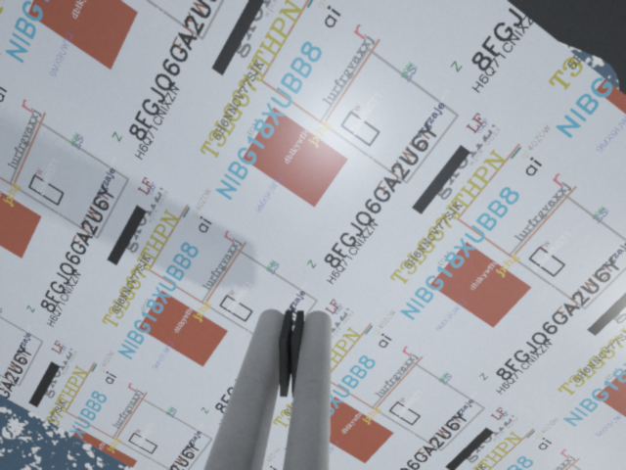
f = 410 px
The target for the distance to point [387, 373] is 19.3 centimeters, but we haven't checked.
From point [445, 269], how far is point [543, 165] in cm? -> 4.3 centimeters
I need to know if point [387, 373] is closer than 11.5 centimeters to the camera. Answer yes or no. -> no
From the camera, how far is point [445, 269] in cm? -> 13.5 centimeters
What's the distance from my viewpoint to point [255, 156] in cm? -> 12.8 centimeters
